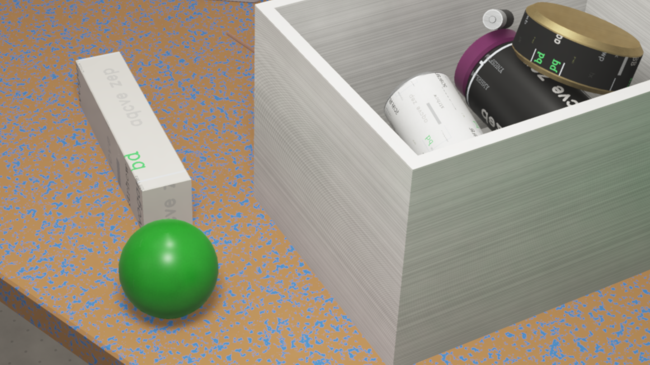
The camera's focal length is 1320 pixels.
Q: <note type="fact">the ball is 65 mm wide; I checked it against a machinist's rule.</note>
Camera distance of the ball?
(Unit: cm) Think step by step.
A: True size = 6.5 cm, as given
Edge pixels: (124, 291), (213, 246)
Size in the image = sqrt((213 - 124)^2 + (291 - 246)^2) = 100 px
Distance from the camera = focal length * true size / size in the image = 1320 * 6.5 / 100 = 85.8 cm
